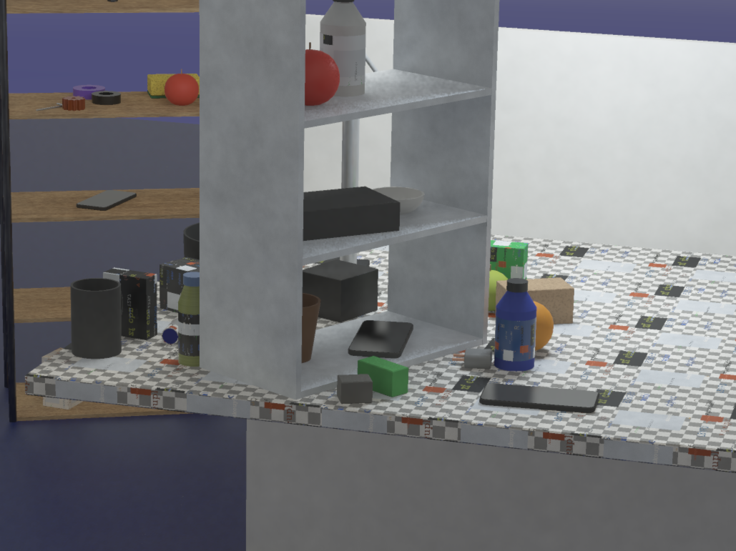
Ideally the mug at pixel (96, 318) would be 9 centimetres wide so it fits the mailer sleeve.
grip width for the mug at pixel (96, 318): 7 centimetres
